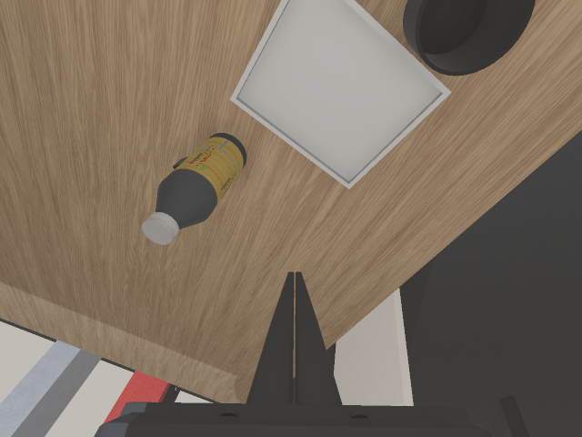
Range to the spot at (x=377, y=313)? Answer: That's 176.3 cm.
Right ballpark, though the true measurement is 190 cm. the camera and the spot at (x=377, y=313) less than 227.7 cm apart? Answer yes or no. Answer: yes
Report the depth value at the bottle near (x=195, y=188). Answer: It's 31.5 cm away.
